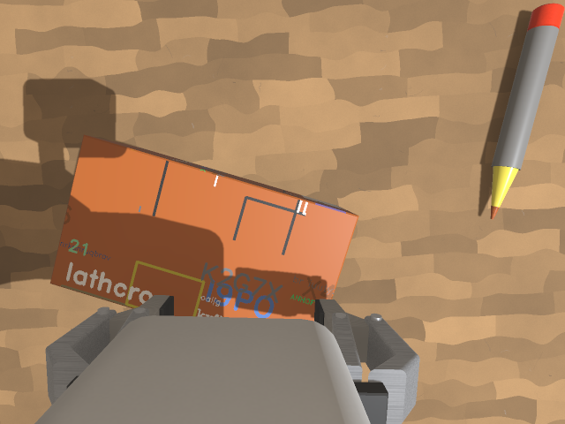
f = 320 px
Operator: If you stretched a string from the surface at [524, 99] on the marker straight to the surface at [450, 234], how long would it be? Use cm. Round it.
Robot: approx 10 centimeters
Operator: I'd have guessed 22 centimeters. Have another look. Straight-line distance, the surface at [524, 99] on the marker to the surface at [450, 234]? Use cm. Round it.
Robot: 10 centimeters or so.
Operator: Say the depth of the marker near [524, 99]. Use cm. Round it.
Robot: It's roughly 22 centimeters from the lens.
